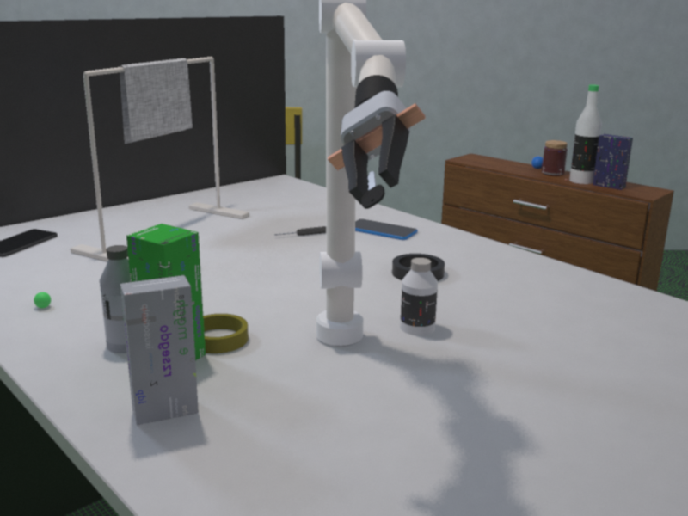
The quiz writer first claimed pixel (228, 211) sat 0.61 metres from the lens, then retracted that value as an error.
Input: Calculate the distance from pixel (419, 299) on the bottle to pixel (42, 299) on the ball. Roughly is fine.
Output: 0.63 metres.
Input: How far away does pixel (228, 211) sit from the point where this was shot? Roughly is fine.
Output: 1.76 metres.
